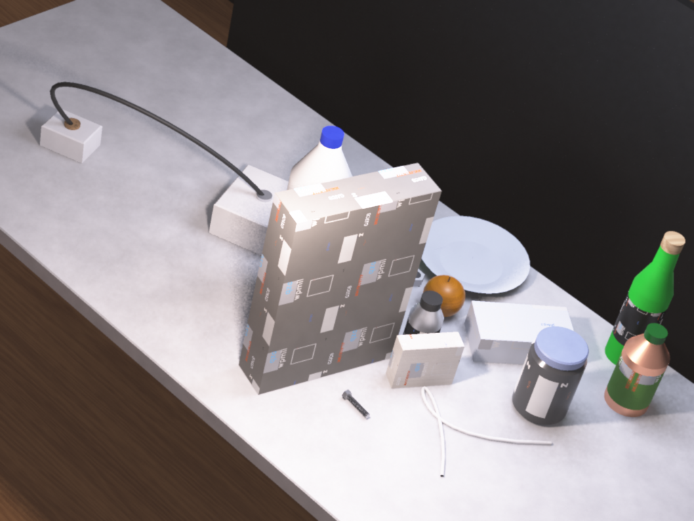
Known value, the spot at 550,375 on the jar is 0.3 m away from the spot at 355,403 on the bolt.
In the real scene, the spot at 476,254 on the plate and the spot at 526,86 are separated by 0.46 m, point to point.
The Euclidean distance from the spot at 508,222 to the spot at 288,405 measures 0.97 m.
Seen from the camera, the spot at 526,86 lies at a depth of 3.03 m.
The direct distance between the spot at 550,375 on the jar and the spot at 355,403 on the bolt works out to 0.3 m.
